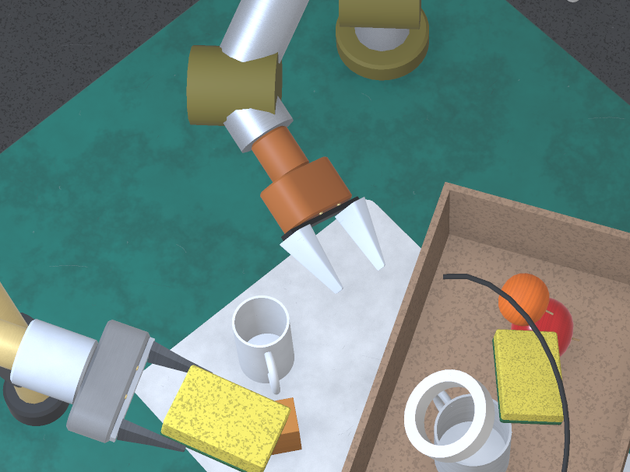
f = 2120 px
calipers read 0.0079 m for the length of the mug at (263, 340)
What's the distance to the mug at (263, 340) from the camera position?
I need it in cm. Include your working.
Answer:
0.0079 m can't be right, so I'll go by the picture.
True span: about 11.1 cm
Edge pixels: (257, 295), (269, 383)
Span in pixels = sqrt((269 - 257)^2 + (383 - 295)^2) = 89 px
Depth = focal length * true span / span in pixels = 2120 * 11.1 / 89 = 264.4 cm
